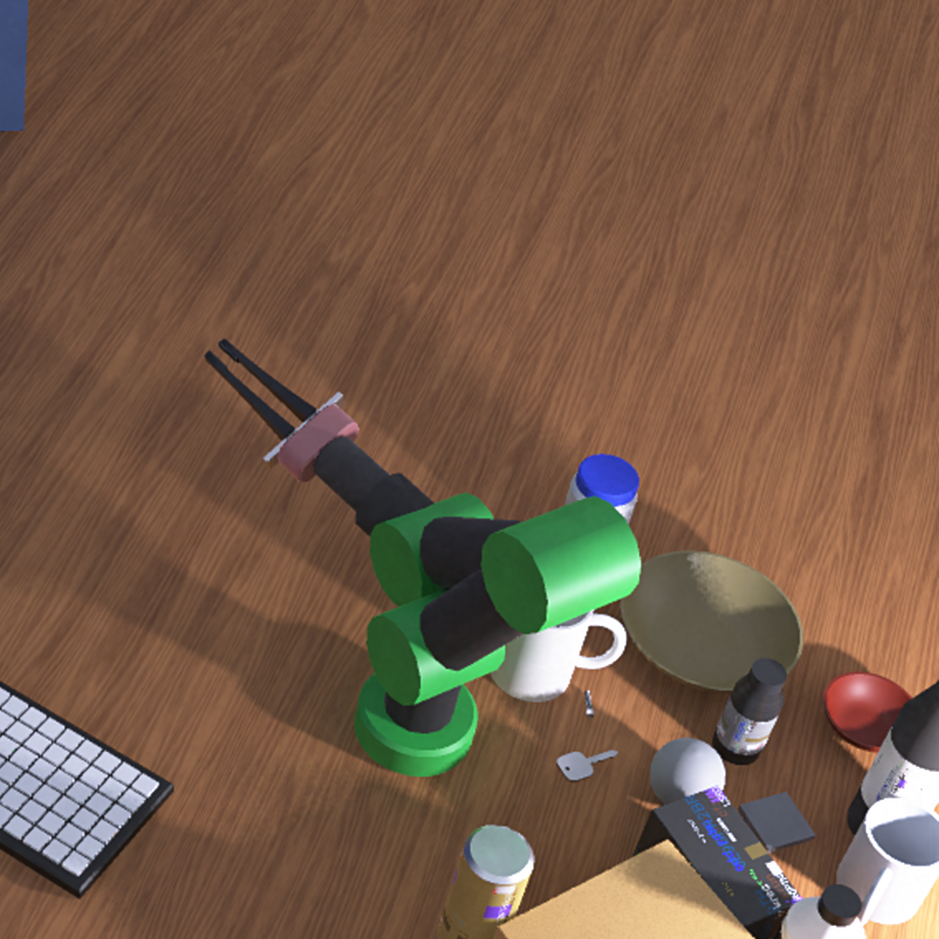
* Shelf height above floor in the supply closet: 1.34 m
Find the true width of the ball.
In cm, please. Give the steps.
Distance from the camera ≈ 171.3 cm
Opposite edges: (649, 777), (719, 758)
Span in the image = sqrt((719 - 649)^2 + (777 - 758)^2) = 73 px
Focal length ≈ 2050 px
Actual span = distance from the camera * span in the image / focal length = 171.3 * 73 / 2050 = 6.1 cm
